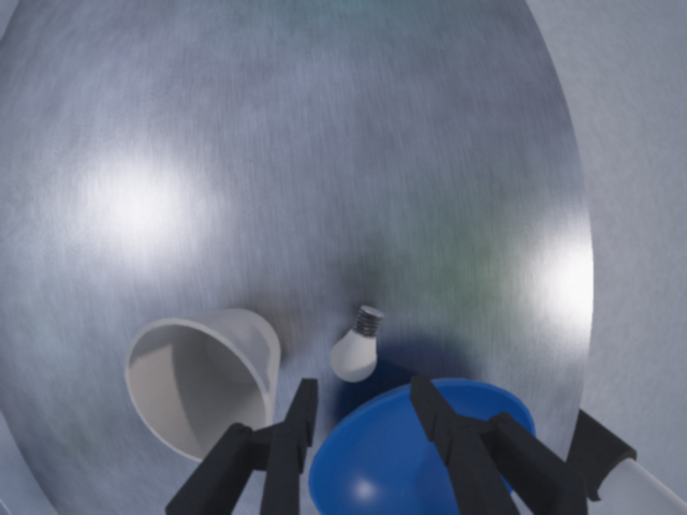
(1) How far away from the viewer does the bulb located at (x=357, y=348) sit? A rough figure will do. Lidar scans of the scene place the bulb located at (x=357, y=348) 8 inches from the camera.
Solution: 8 inches
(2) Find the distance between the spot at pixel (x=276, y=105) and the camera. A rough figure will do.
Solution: Approx. 9 inches
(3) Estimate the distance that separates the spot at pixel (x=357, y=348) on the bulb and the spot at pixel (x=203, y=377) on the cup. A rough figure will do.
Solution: Approx. 5 inches
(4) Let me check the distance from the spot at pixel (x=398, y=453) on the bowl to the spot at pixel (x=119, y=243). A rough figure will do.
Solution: Approx. 13 inches
